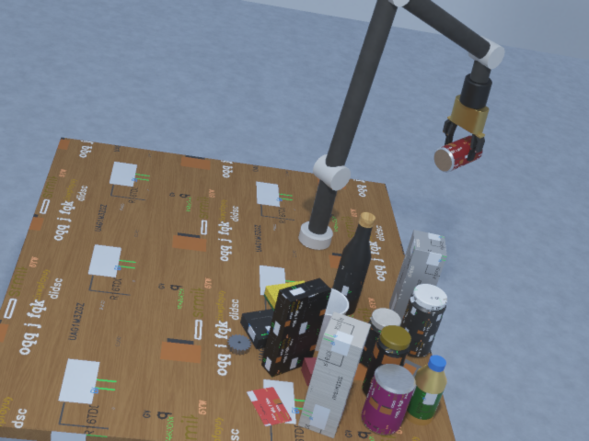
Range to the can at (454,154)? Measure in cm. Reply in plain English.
217 cm from the camera.
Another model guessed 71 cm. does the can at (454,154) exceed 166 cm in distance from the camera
Yes
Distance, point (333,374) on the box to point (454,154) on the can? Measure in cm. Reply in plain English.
About 89 cm apart.
